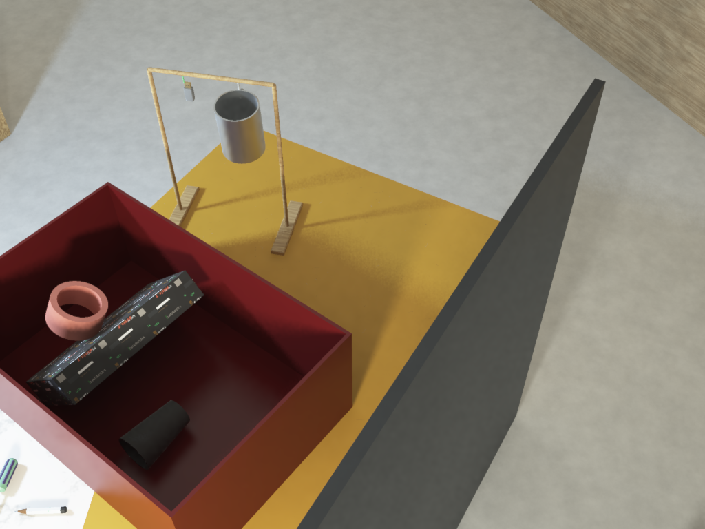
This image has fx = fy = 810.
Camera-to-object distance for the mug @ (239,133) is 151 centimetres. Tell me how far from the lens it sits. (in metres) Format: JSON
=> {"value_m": 1.51}
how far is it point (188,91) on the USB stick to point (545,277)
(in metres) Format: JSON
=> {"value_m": 0.83}
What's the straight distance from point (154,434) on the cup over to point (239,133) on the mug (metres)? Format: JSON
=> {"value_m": 0.56}
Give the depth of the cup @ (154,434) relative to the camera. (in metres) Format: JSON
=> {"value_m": 1.37}
